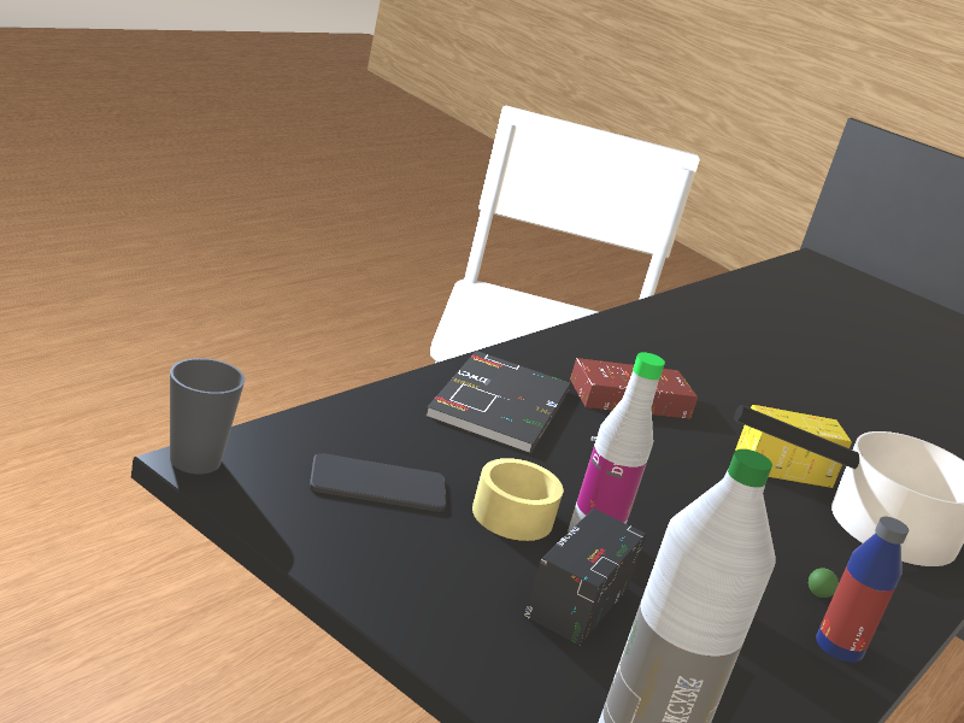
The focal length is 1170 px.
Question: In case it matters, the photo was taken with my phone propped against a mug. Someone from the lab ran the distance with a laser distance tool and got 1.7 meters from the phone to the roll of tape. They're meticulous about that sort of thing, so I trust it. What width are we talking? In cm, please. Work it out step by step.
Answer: Depth = 170.0 cm, as given
Opposite edges: (478, 489), (557, 510)
Span in the image = √((557 − 478)² + (510 − 489)²) = 82 px
Real span = depth × span in the image ÷ focal length = 170.0 × 82 ÷ 1170 = 11.9 cm
